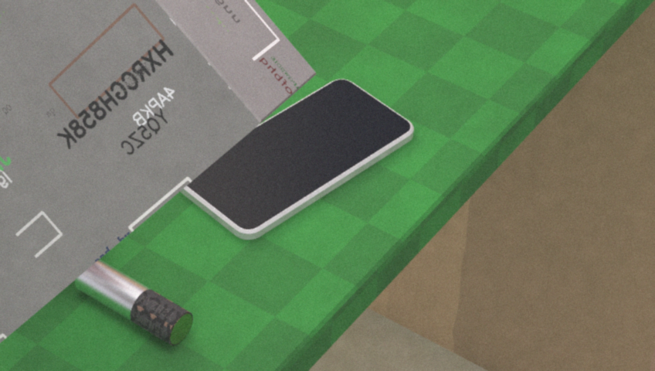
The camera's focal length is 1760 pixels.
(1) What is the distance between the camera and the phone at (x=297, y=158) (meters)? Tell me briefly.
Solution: Roughly 1.081 m.
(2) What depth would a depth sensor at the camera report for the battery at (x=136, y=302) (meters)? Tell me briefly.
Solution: Maybe 0.974 m.
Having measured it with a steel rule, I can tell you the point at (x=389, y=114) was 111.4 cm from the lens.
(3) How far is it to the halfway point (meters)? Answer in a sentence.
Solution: That comes to 0.557 m.
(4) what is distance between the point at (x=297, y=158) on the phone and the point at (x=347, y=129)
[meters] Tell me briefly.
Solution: Straight line: 0.042 m.
